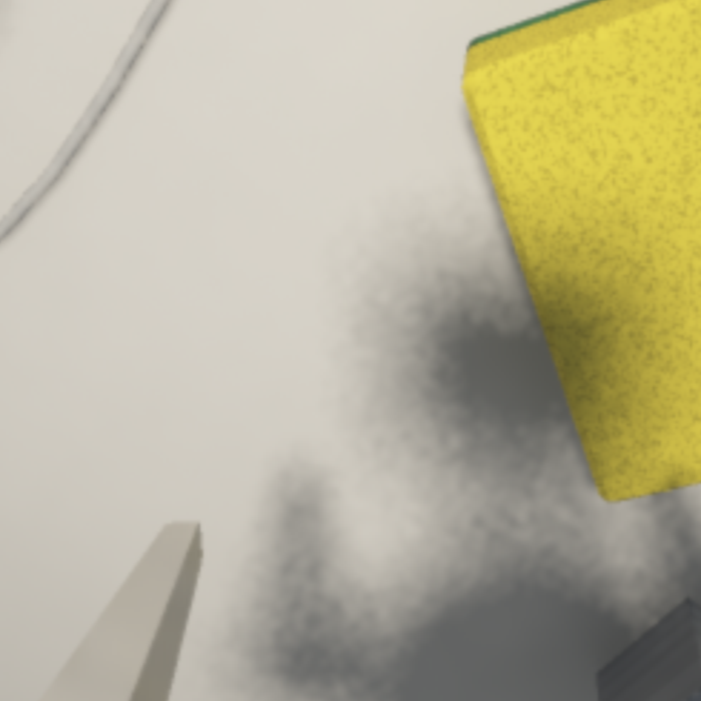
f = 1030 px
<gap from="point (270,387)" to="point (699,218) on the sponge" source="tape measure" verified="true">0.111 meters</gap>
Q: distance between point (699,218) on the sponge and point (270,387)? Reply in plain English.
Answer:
A straight line from point (699,218) on the sponge to point (270,387) would be 0.111 meters long.
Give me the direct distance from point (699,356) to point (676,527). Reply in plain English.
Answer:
Taking depth into account, point (699,356) and point (676,527) are 0.072 meters apart.
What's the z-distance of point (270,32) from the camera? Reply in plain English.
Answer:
Seen from the camera, point (270,32) lies at a depth of 0.21 meters.
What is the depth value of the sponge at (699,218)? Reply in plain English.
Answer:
The sponge at (699,218) is at a depth of 0.187 meters.
